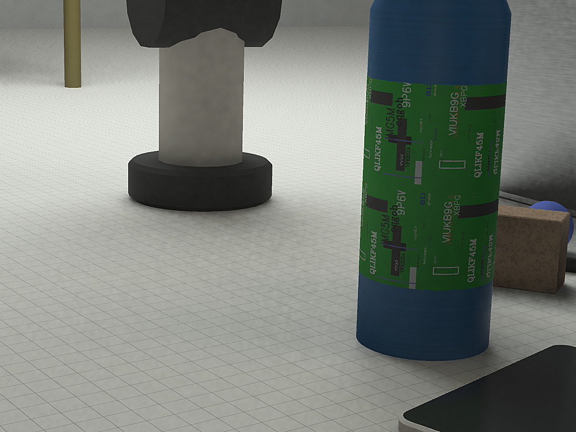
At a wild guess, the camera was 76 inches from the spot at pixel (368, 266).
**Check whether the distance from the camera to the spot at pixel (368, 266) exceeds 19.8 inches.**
yes

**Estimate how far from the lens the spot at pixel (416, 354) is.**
The spot at pixel (416, 354) sits about 24.3 inches away.

